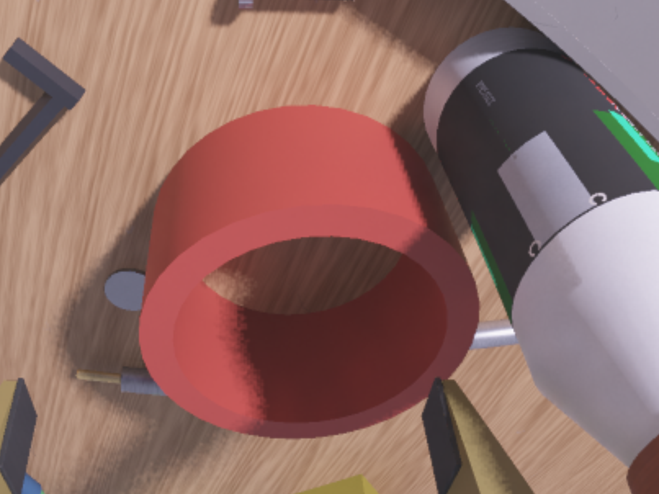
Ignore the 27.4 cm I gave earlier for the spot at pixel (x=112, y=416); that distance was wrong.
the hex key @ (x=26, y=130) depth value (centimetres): 17.3
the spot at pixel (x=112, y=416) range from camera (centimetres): 27.3
